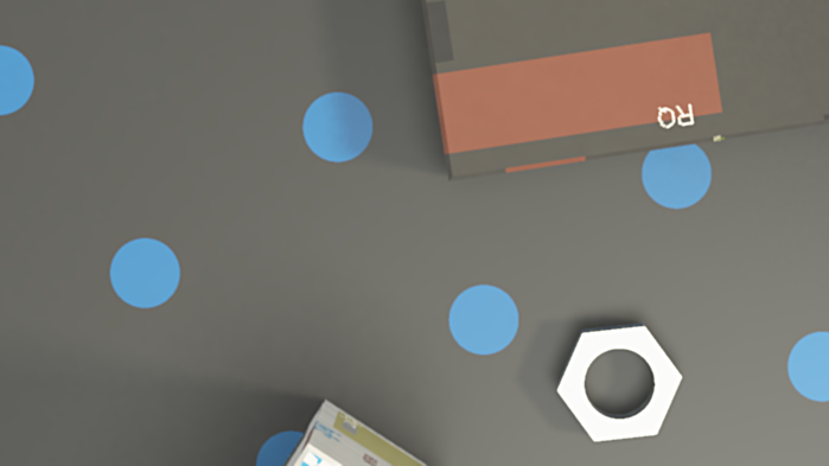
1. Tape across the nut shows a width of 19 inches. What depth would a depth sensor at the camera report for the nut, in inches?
roughly 29.6 inches
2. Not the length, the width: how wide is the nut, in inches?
19 inches can't be right. It looks like about 0.7 inches.
